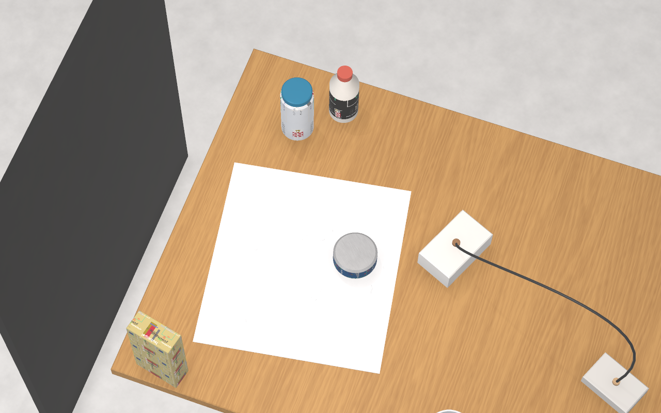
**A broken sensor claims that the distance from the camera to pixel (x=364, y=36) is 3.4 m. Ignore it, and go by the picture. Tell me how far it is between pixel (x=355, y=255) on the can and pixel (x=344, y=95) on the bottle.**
0.32 m

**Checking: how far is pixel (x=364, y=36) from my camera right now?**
3.94 m

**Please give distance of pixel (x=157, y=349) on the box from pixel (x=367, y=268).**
0.45 m

